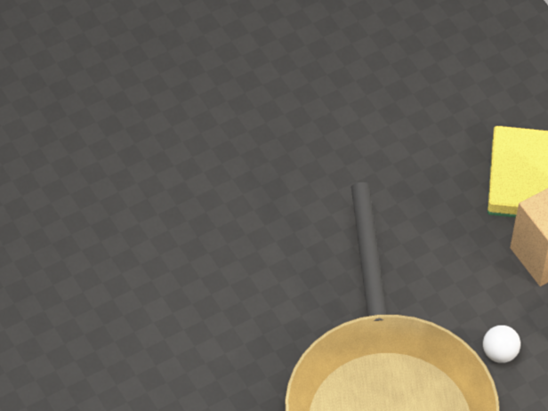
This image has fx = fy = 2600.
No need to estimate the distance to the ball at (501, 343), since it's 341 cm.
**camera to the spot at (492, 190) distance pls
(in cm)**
356

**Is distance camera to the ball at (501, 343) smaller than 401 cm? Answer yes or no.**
Yes

